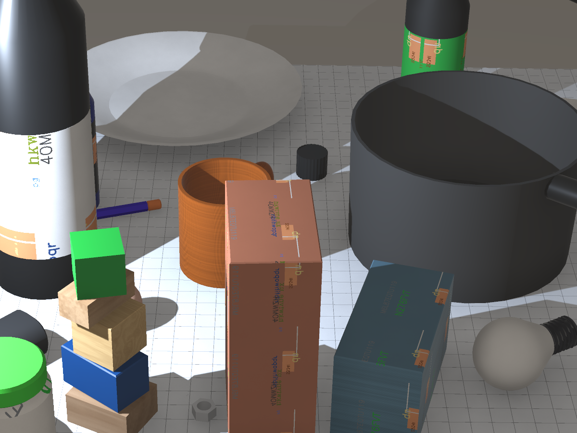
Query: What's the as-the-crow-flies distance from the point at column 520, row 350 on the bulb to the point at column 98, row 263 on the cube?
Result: 12.6 inches
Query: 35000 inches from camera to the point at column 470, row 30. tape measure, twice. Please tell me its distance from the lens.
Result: 35000 inches can't be right. It looks like about 132.4 inches.
